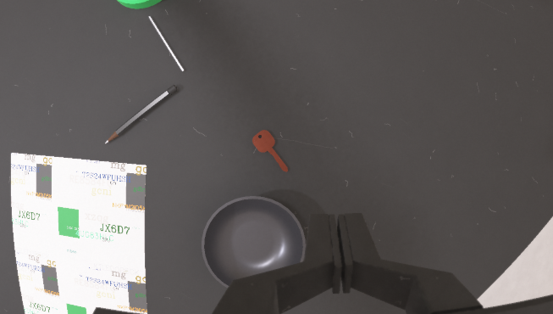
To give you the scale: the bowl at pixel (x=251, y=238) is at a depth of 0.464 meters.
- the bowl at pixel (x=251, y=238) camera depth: 0.464 meters
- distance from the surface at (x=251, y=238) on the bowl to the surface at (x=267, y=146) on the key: 0.131 meters
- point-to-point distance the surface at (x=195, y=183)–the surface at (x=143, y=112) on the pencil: 0.123 meters
